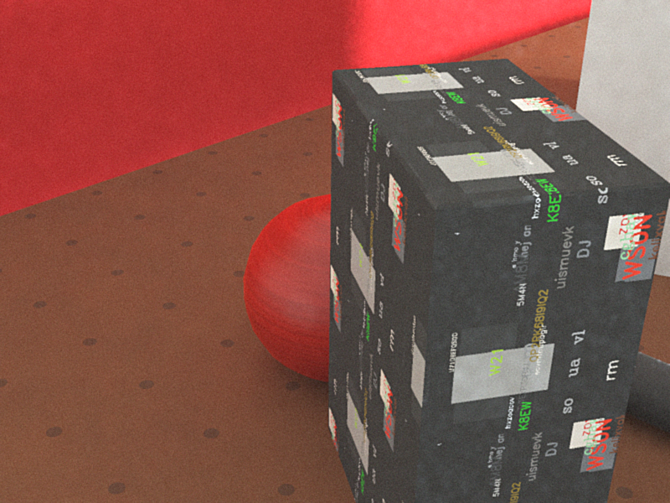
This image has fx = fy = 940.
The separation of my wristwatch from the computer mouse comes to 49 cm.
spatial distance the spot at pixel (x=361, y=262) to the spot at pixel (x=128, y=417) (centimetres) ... 14
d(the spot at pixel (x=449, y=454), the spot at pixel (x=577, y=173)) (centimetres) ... 8
